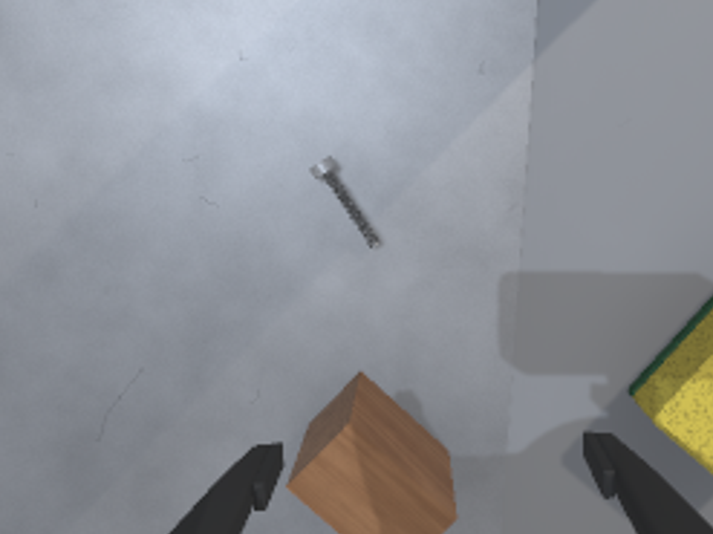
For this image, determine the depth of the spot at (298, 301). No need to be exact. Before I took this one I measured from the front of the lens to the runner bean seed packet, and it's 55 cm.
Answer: about 25 cm
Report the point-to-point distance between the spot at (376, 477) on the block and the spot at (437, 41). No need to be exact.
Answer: about 15 cm
